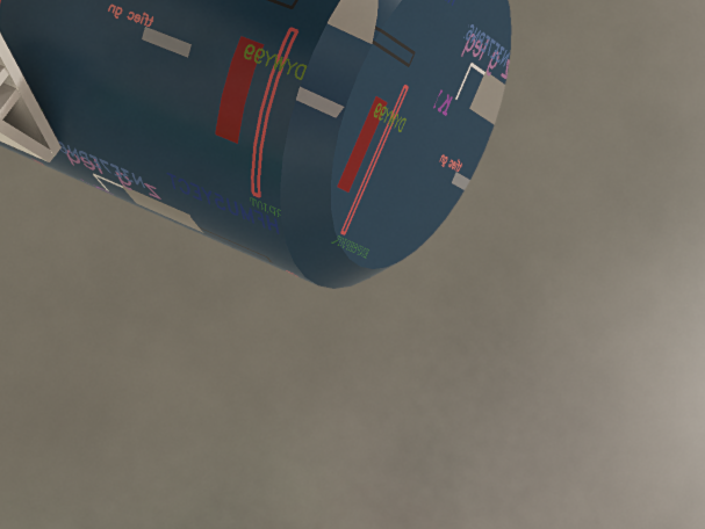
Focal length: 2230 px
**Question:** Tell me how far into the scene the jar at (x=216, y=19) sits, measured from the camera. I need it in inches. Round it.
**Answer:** 15 in

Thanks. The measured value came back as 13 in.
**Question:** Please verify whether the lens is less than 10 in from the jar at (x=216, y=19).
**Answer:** no

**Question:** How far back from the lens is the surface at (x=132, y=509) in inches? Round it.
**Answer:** 44 in

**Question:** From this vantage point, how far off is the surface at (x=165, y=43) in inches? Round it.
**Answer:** 13 in

